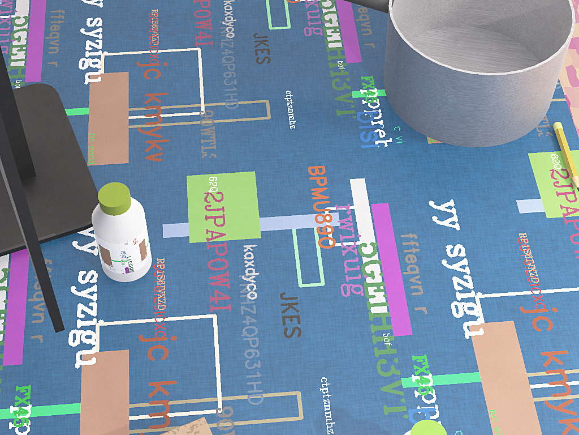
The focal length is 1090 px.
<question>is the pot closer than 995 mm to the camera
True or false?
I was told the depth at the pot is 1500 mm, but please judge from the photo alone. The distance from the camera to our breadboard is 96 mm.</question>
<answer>false</answer>
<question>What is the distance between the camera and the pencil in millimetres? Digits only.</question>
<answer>1194</answer>
